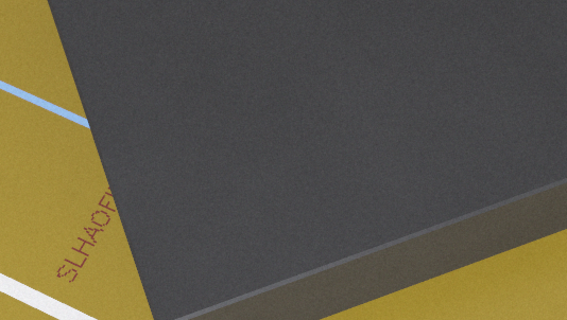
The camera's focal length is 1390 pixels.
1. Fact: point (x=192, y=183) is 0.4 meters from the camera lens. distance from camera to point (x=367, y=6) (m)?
0.421 meters
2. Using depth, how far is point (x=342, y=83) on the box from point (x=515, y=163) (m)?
0.056 meters
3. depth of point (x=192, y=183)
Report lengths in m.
0.4 meters
